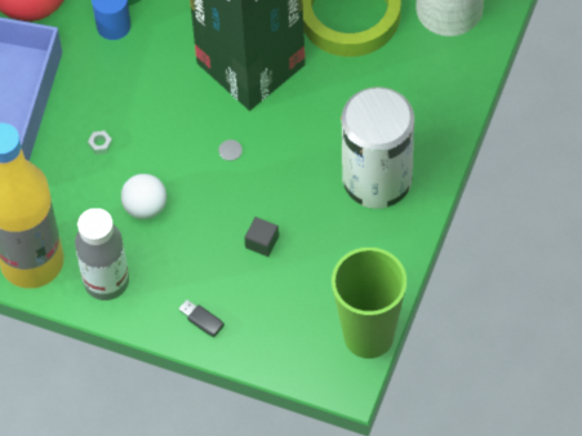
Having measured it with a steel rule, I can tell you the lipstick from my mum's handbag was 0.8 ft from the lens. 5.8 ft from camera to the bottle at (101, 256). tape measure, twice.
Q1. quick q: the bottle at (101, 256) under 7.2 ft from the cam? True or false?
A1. True.

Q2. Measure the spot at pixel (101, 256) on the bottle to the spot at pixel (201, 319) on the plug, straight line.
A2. Roughly 0.3 ft.

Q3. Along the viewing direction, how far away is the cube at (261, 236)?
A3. Roughly 6 ft.

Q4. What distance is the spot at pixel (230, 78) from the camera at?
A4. Roughly 6.2 ft.

